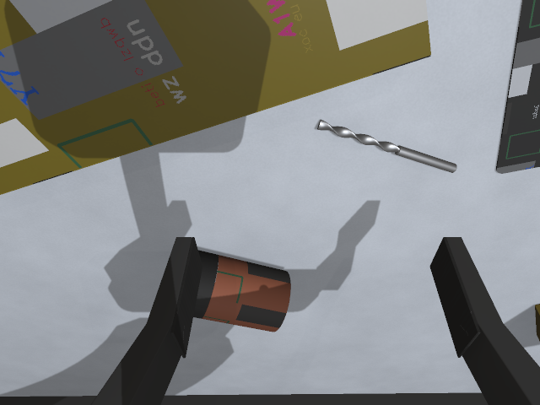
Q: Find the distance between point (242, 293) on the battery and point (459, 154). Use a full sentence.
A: In the real scene, point (242, 293) on the battery and point (459, 154) are separated by 116 millimeters, point to point.
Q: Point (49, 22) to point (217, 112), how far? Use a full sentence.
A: The segment joining point (49, 22) and point (217, 112) has a length of 51 millimeters.
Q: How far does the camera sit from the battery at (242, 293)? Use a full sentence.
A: Along the camera's viewing axis, the battery at (242, 293) is 186 millimeters out.
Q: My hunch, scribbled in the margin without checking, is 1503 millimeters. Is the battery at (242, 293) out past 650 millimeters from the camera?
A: Nope.
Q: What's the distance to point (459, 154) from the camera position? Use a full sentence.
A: The depth of point (459, 154) is 152 millimeters.
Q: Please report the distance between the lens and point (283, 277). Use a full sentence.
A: Seen from the camera, point (283, 277) lies at a depth of 199 millimeters.
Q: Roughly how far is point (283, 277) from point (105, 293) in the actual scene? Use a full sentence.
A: The straight-line distance between point (283, 277) and point (105, 293) is 115 millimeters.
